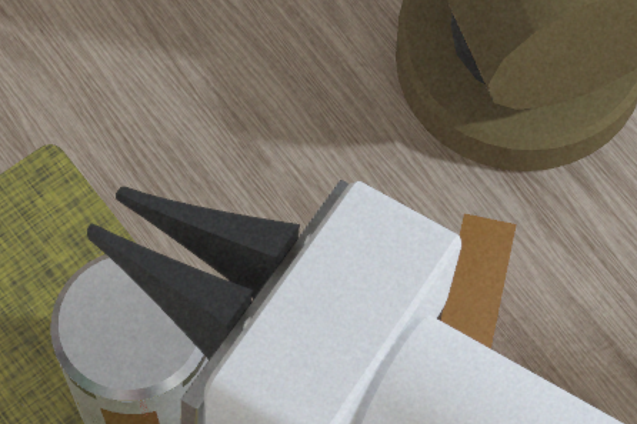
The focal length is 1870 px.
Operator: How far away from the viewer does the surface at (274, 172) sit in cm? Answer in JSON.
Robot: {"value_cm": 100.8}
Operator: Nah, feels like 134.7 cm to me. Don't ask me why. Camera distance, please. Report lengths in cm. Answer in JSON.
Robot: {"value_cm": 100.8}
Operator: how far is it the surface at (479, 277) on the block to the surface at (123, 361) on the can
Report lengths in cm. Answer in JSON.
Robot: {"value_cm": 19.6}
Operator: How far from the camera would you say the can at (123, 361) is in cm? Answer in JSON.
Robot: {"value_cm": 85.1}
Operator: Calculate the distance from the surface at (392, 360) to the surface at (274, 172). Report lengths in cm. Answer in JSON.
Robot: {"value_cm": 46.9}
